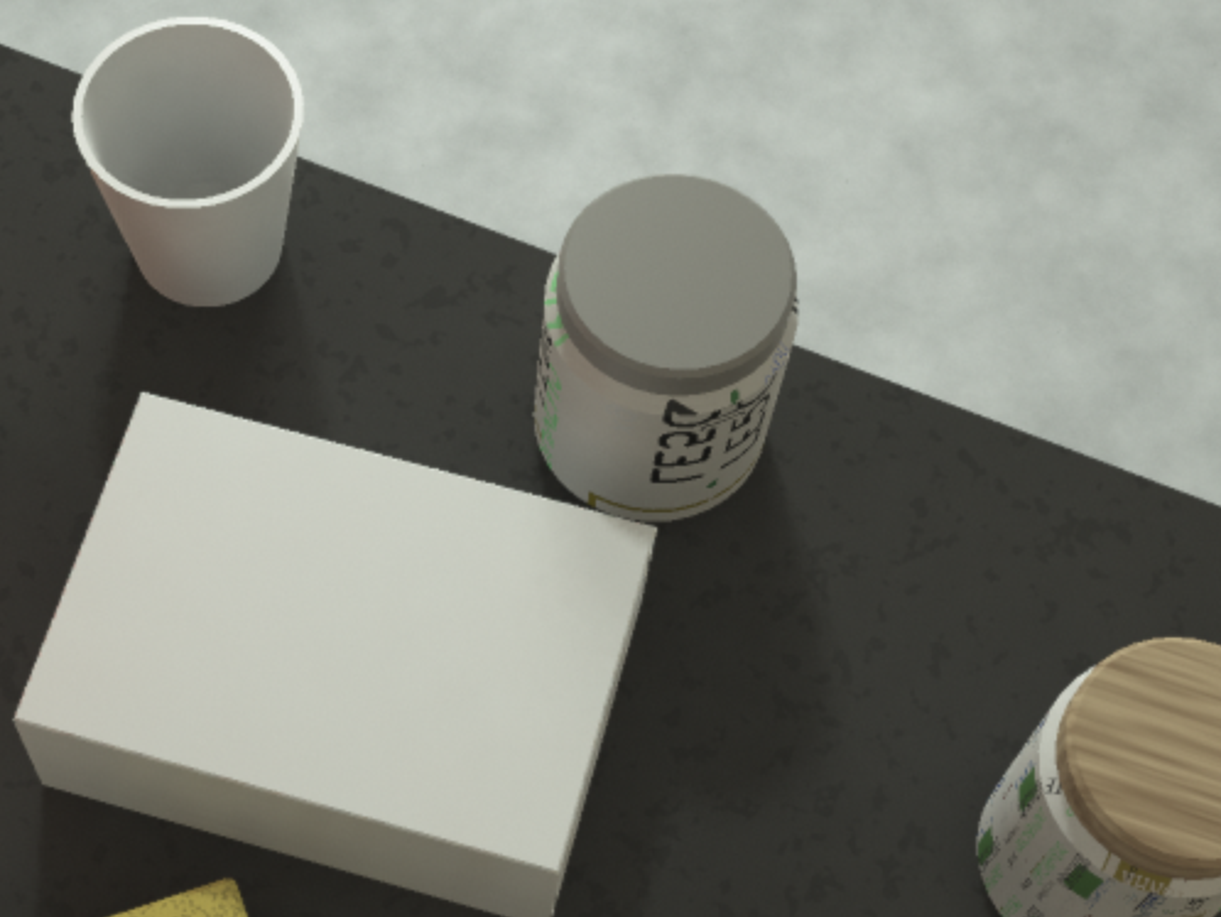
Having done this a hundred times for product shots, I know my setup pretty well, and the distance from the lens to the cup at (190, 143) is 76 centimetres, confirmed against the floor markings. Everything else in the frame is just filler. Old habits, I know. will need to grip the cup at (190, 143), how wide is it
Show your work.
Depth = 76.0 cm, as given
Opposite edges: (107, 204), (303, 107)
Span in pixels = √((303 − 107)² + (204 − 107)²) = 219 px
Focal length ≈ 2270 px
Actual span = depth × span in pixels / focal length = 76.0 × 219 / 2270 = 7.3 cm
